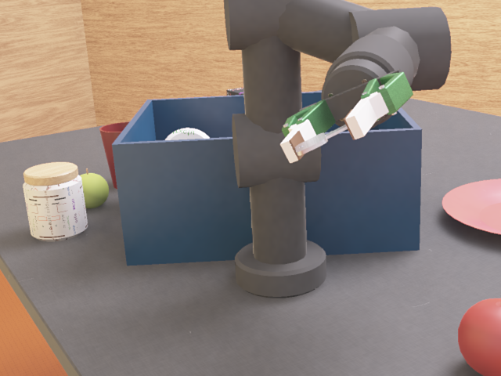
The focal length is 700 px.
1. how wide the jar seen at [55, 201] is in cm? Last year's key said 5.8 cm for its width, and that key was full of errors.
About 8.1 cm.
